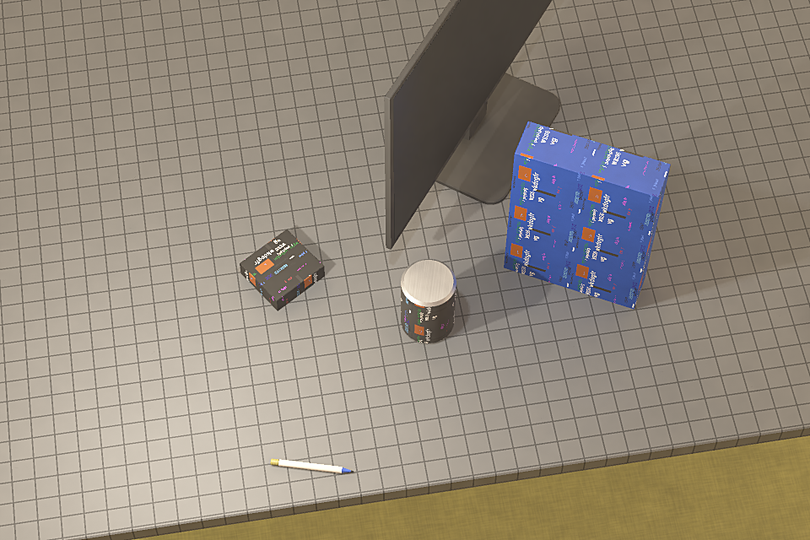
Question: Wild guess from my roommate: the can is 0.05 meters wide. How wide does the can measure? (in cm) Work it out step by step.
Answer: Depth: about 242.5 cm
Opposite edges: (401, 301), (455, 301)
Span in the image = 455 - 401 = 54 px
Focal length: about 1820 px
Physical span = depth * span in the image / focal length = 242.5 * 54 / 1820 = 7.2 cm
